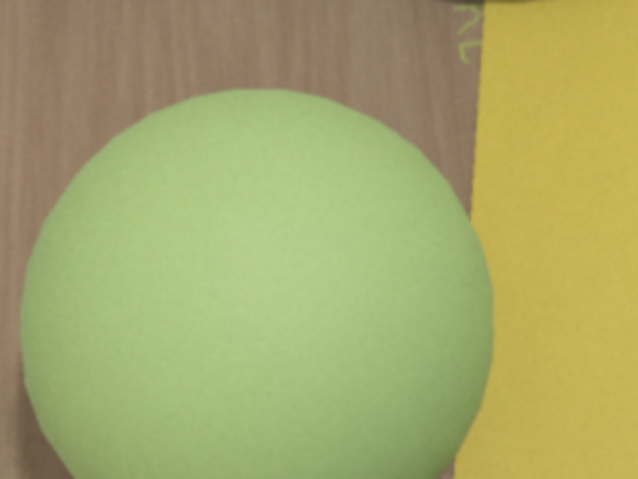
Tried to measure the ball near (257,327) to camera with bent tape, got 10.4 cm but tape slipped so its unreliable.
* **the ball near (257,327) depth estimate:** 19.7 cm.
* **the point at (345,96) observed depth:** 28.5 cm.
